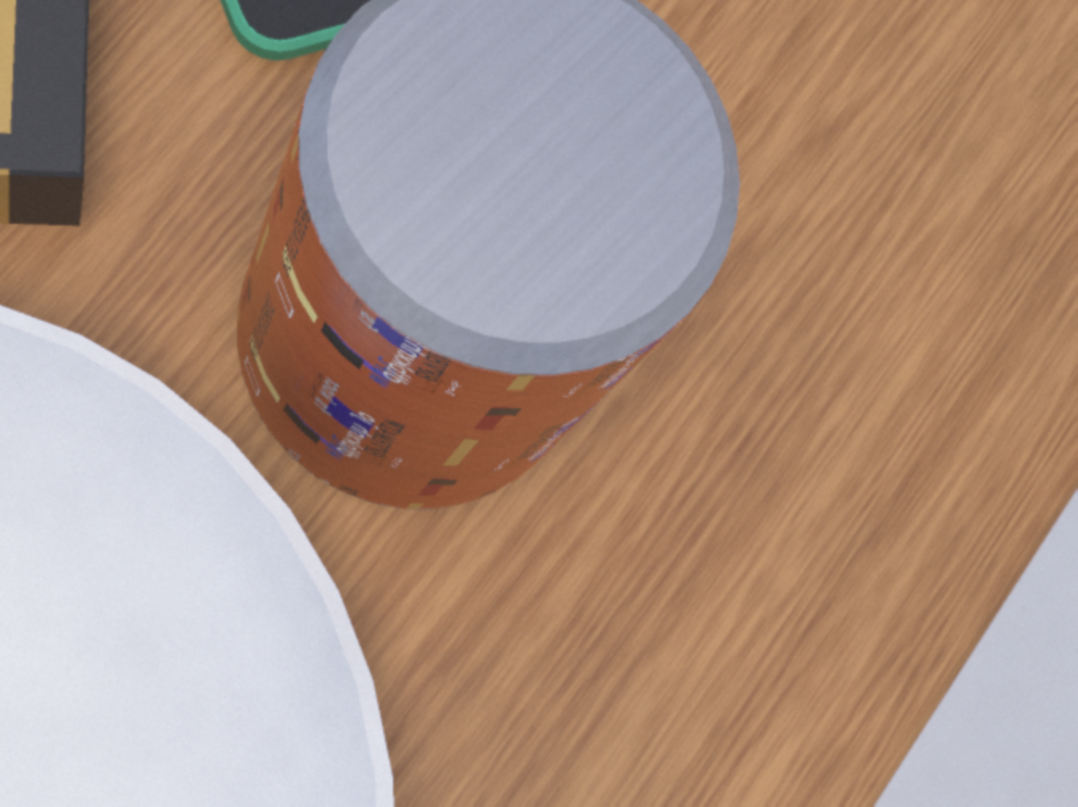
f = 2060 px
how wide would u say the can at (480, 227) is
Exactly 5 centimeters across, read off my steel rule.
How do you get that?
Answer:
True size = 5.0 cm (given)
Answer: 5.0 cm
